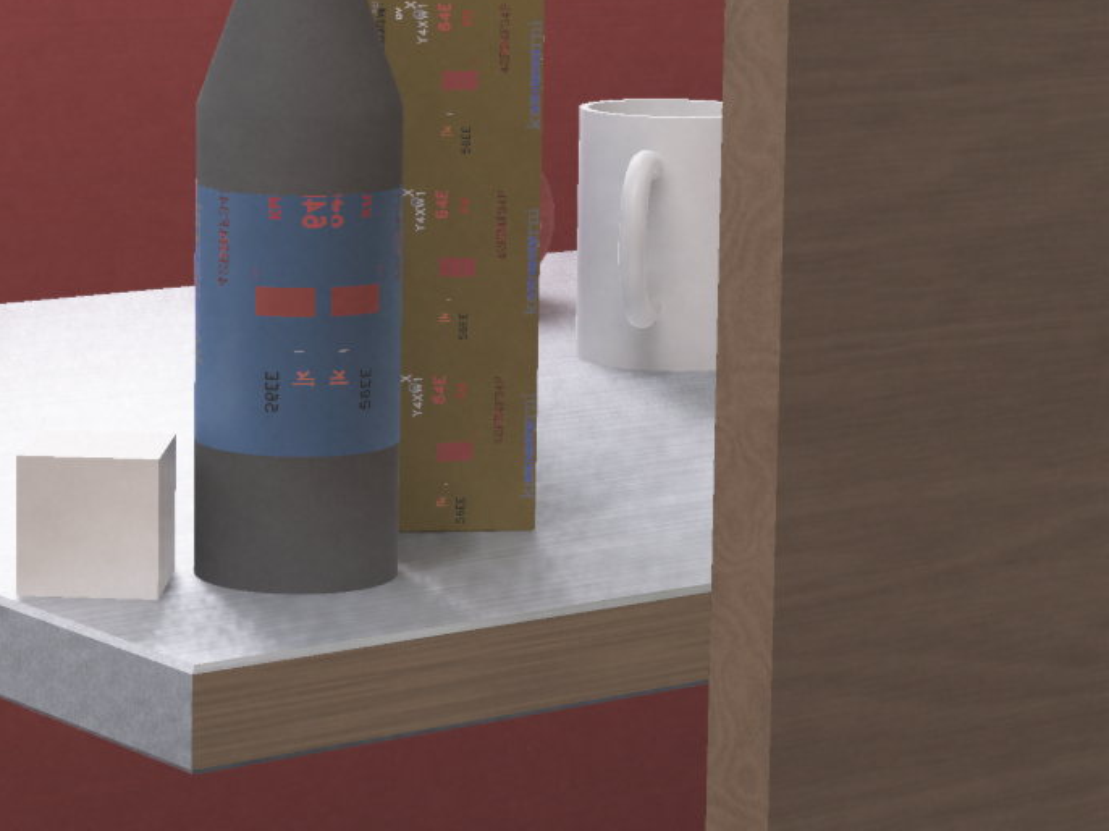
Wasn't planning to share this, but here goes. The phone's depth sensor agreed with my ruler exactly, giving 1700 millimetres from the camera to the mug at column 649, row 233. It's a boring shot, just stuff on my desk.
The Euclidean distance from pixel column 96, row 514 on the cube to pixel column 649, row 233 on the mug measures 494 millimetres.
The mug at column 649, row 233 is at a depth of 1700 millimetres.
